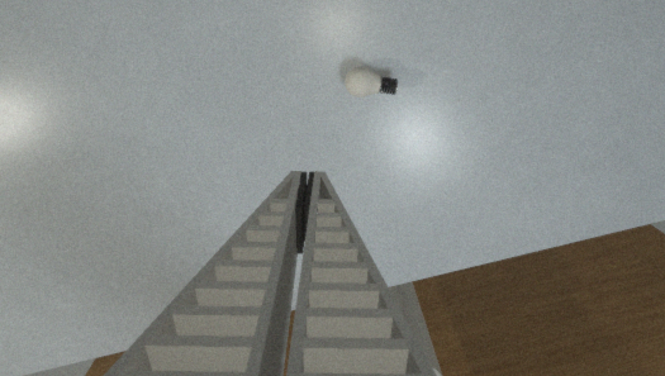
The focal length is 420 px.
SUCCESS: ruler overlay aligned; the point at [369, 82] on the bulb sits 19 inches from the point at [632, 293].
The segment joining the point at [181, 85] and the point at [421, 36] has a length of 6.9 inches.
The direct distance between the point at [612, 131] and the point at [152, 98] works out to 13.8 inches.
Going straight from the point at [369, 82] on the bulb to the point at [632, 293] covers 19 inches.
